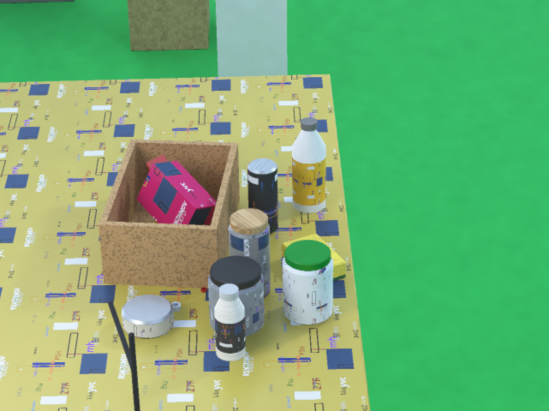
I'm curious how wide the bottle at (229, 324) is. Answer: ~0.05 meters
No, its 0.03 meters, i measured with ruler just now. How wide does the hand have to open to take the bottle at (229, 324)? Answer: 0.03 meters
